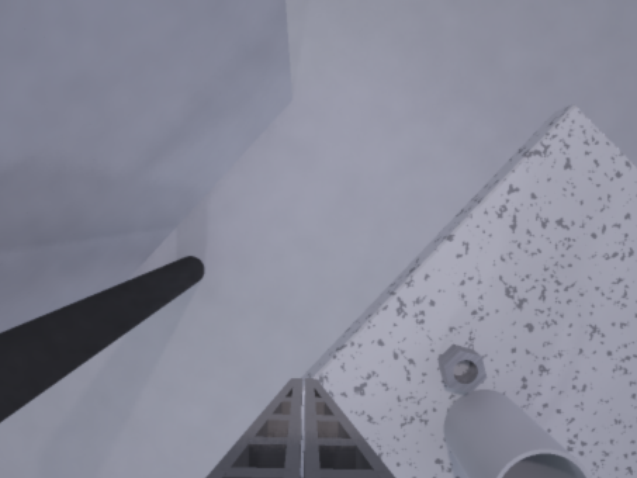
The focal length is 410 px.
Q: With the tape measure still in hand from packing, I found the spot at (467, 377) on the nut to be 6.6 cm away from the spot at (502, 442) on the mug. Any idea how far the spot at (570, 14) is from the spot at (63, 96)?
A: 144.9 cm
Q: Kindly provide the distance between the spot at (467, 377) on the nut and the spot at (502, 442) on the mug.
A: 6.6 cm
